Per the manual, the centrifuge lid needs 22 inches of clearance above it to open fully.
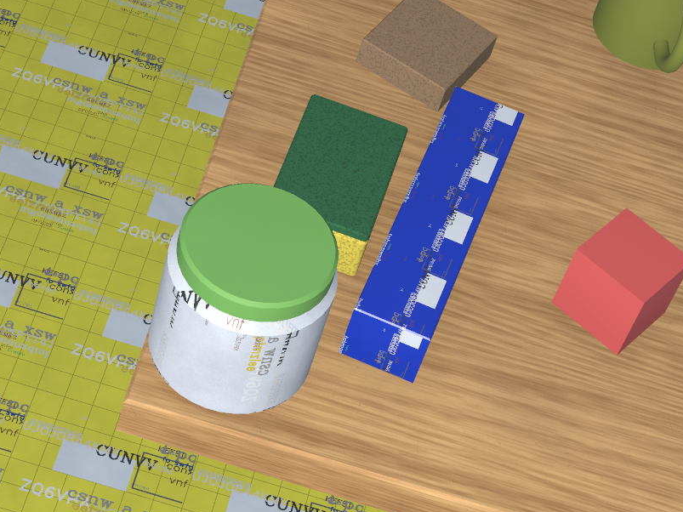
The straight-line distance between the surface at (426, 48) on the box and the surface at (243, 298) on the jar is 12.1 inches.
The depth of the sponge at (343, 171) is 46.5 inches.
